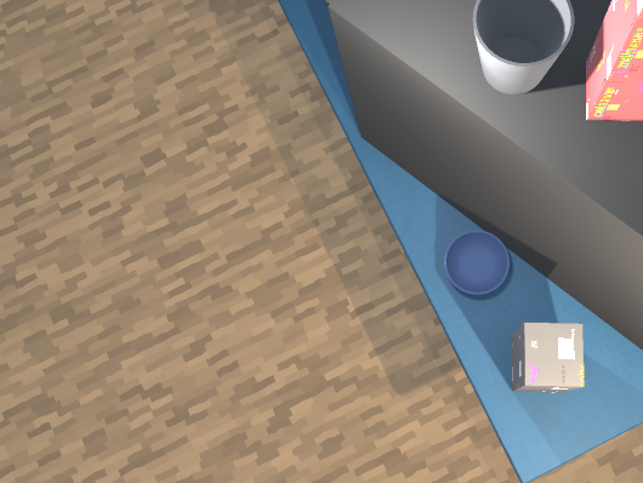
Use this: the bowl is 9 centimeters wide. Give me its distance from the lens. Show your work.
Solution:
Physical size: about 9.0 cm (given)
Edges: (444, 262), (508, 262)
Apparent size = 508 - 444 = 64 px
Focal length: about 1000 px
Distance = focal length * physical size / apparent size = 1000 * 9.0 / 64 = 140.6 cm
